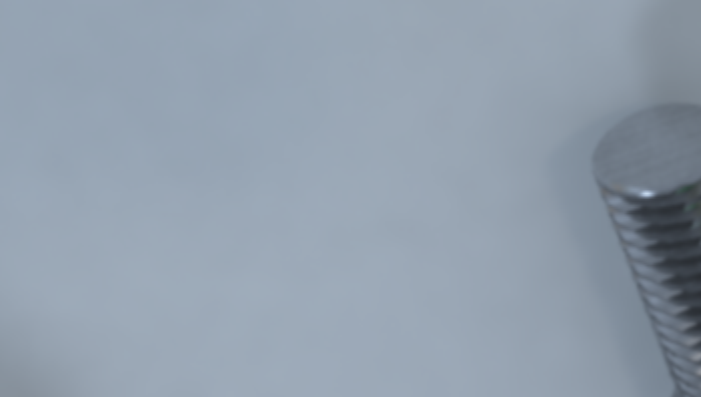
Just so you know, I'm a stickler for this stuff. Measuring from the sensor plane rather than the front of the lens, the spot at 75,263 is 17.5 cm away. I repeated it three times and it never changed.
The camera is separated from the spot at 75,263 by 17.5 cm.
